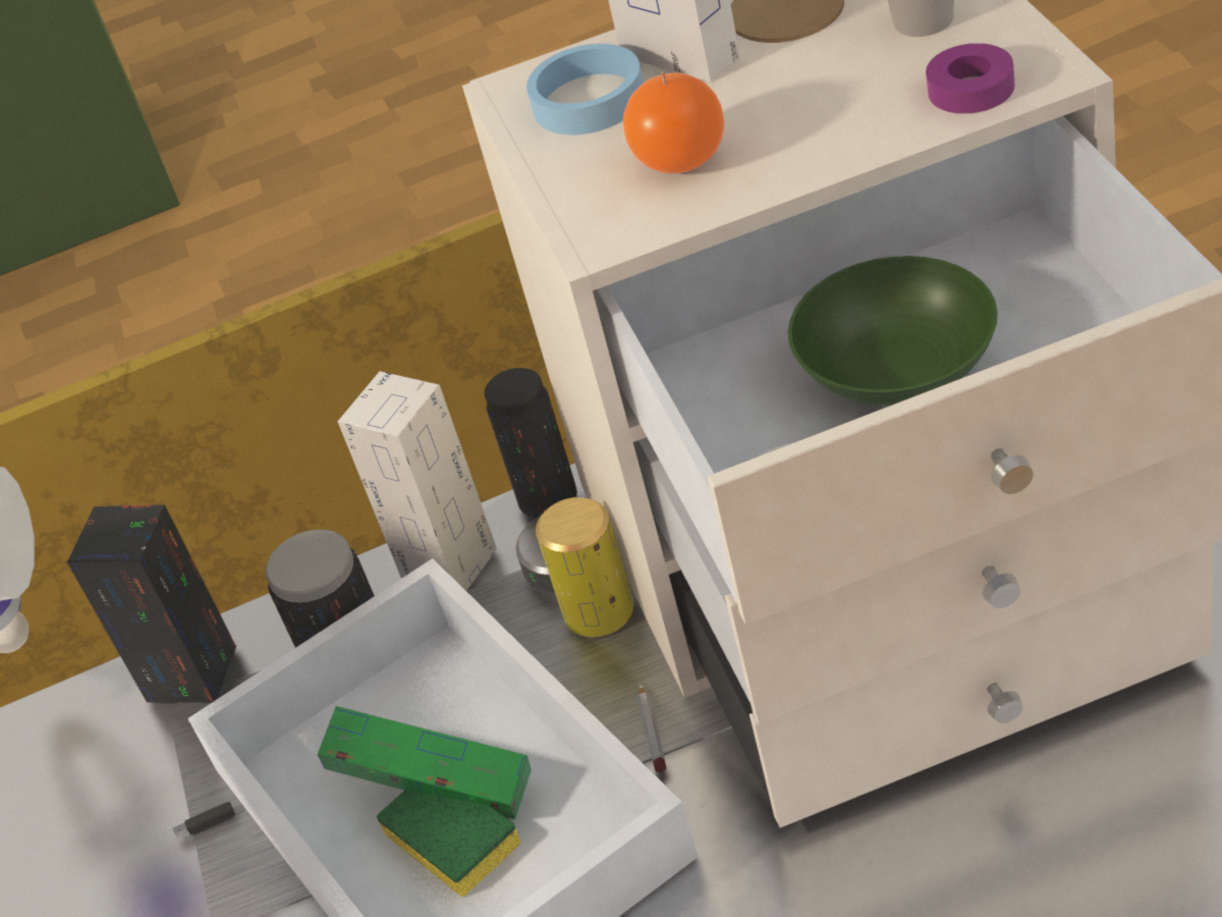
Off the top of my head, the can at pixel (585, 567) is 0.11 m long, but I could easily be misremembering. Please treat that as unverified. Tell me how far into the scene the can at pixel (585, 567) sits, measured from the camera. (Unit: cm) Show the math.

Real size ≈ 13.3 cm
Edges: (564, 499), (608, 634)
Size in the image = √((608 − 564)² + (634 − 499)²) = 142 px
Focal length ≈ 1960 px
Distance = focal length × real size / size in the image = 1960 × 13.3 / 142 = 183.6 cm
